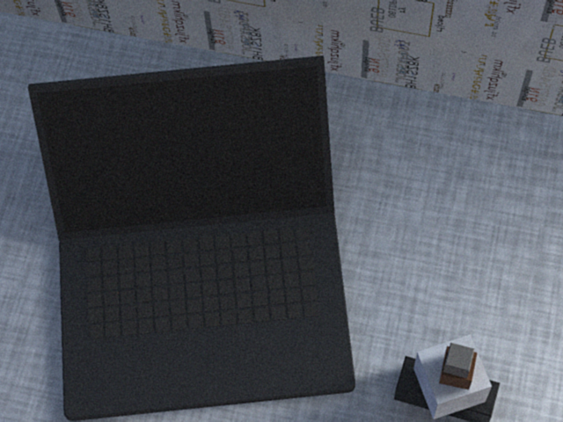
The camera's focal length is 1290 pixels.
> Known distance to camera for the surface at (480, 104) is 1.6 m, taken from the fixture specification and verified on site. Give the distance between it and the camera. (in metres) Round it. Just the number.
1.6
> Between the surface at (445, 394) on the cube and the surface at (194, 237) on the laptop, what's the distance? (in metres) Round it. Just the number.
0.4
